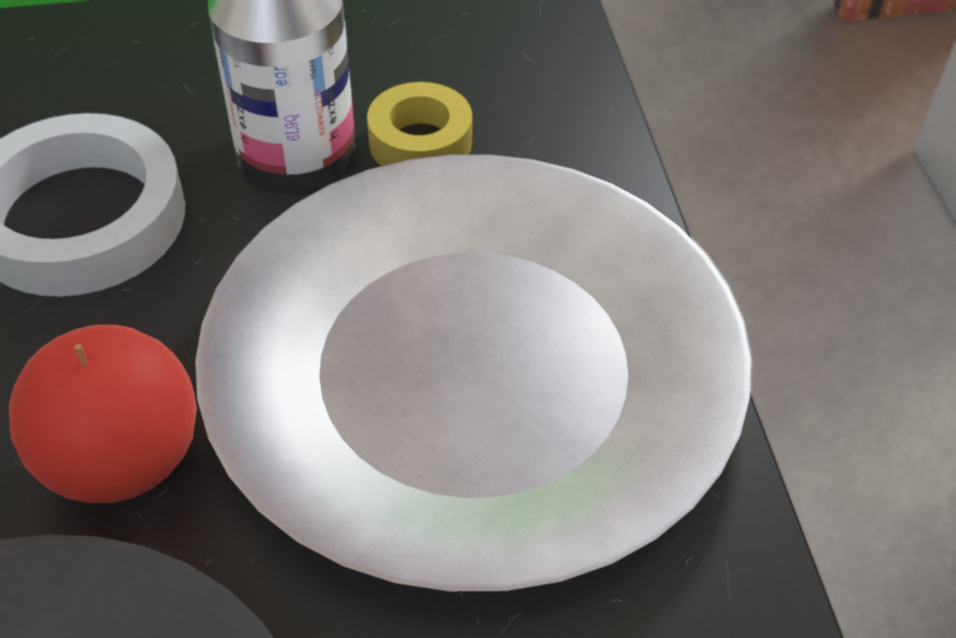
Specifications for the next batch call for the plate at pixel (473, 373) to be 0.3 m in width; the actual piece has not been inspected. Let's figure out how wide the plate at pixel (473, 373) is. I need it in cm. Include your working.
Distance ≈ 51.7 cm
Endpoints: (196, 372), (749, 372)
Apparent size = 749 - 196 = 553 px
Focal length ≈ 1190 px
Real size = distance * apparent size / focal length = 51.7 * 553 / 1190 = 24.0 cm
